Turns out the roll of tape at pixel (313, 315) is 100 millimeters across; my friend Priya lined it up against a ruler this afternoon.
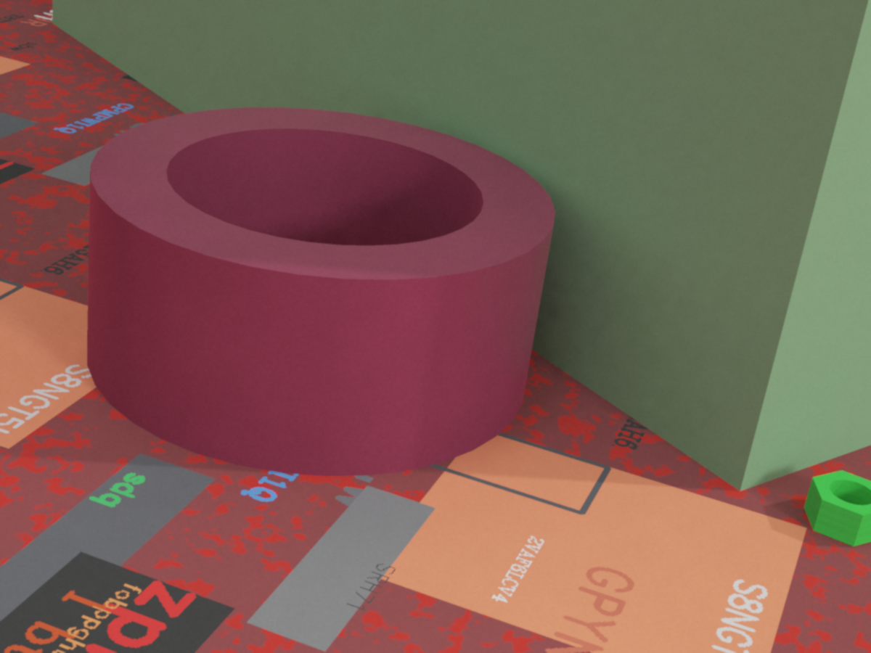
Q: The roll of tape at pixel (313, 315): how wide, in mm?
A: 100 millimeters
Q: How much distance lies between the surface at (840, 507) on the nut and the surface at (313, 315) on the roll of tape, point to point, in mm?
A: around 118 millimeters
